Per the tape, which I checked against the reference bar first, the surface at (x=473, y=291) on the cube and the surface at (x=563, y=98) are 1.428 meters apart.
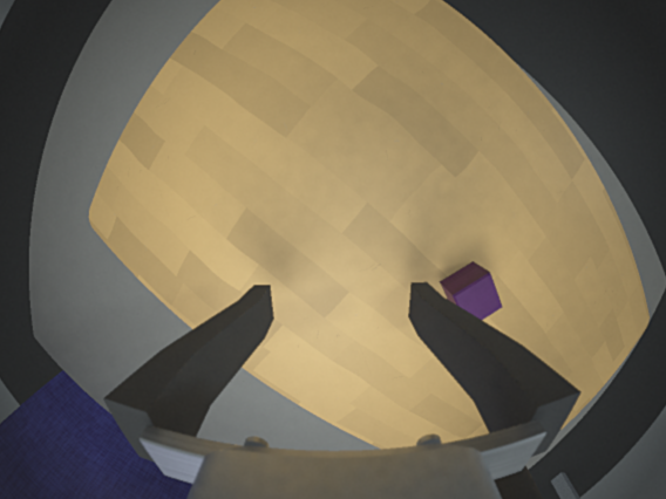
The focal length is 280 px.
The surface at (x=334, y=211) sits 0.193 meters from the camera.
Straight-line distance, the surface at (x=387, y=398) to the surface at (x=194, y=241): 0.217 meters.
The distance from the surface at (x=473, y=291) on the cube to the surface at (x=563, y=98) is 1.428 meters.
